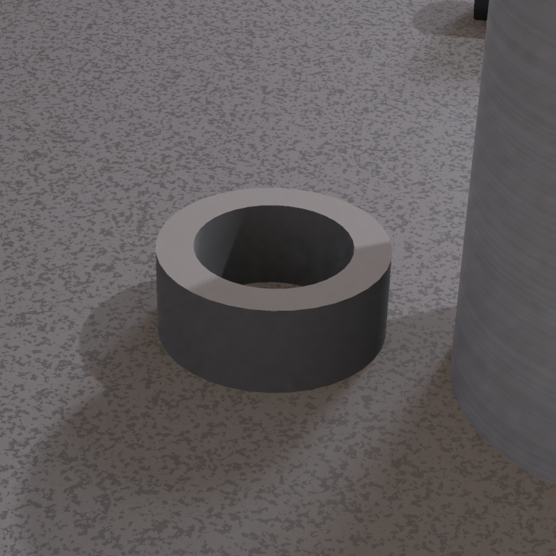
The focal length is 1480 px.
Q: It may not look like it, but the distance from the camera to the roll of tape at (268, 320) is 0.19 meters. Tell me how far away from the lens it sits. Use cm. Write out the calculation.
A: Depth: about 19.0 cm (from the question)
There's nothing to calculate: the depth is 19.0 cm.
